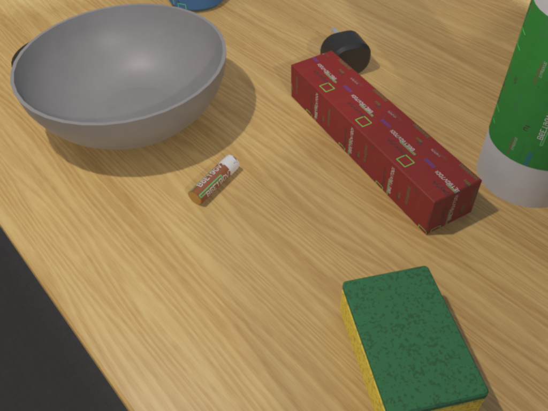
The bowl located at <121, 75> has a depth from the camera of 21.8 in.
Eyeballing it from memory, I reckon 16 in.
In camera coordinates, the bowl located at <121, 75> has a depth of 21.8 in.
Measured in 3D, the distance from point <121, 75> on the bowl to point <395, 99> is 10.6 in.
